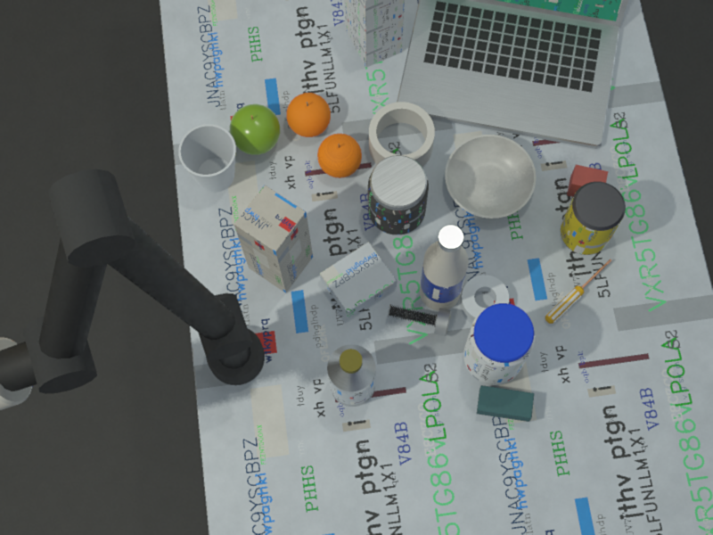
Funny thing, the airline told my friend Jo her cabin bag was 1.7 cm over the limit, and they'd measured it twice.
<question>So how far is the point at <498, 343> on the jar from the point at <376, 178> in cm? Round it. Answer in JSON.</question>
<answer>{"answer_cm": 29}</answer>
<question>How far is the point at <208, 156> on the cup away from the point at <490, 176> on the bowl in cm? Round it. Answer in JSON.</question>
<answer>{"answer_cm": 43}</answer>
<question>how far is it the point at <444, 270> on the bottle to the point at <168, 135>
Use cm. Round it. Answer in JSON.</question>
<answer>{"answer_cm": 120}</answer>
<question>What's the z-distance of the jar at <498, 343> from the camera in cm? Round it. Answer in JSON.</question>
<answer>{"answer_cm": 143}</answer>
